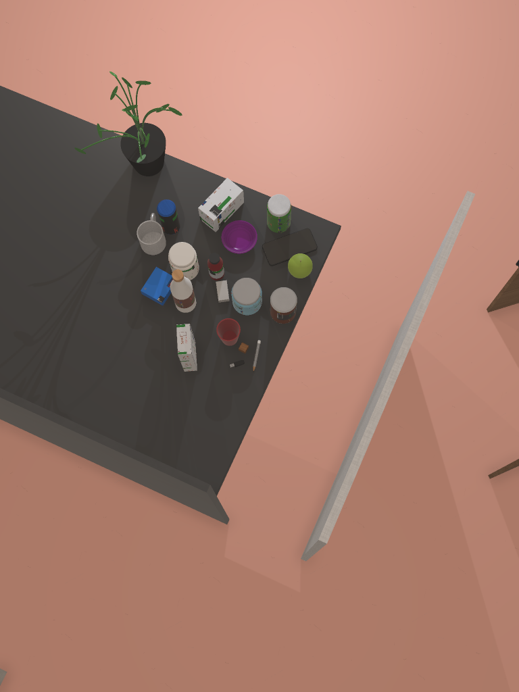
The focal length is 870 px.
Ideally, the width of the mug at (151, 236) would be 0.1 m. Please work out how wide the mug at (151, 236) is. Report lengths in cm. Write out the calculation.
Depth ≈ 254.9 cm
Edge pixels: (138, 239), (162, 230)
Size in pixels = √((162 - 138)² + (239 - 230)²) = 26 px
Actual size = depth · size in pixels / focal length = 254.9 · 26 / 870 = 7.6 cm
